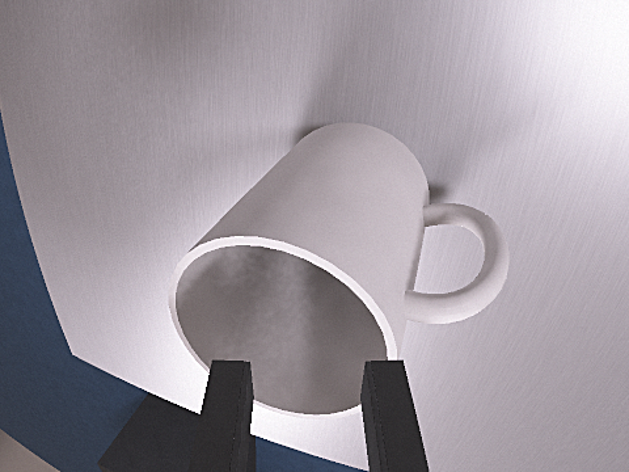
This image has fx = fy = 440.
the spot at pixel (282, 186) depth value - 15.2 centimeters
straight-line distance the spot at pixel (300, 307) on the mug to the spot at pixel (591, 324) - 17.9 centimeters
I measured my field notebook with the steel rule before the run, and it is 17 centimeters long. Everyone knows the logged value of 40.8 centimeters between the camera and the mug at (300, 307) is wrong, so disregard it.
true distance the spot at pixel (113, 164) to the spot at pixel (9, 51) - 13.2 centimeters
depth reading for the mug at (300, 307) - 21.4 centimeters
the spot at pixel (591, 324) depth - 22.7 centimeters
